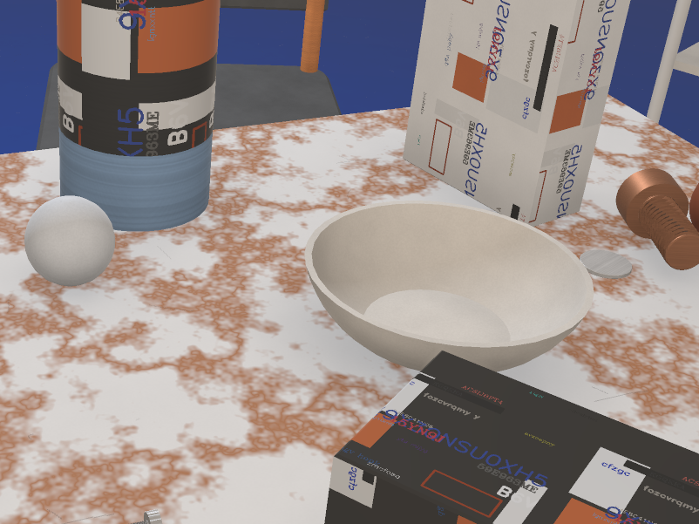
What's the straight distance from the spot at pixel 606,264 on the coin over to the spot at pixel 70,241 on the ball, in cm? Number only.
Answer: 26
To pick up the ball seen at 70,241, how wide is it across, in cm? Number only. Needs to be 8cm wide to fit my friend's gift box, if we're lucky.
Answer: 4
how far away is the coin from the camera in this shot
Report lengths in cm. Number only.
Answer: 57
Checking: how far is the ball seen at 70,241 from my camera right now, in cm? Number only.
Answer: 51
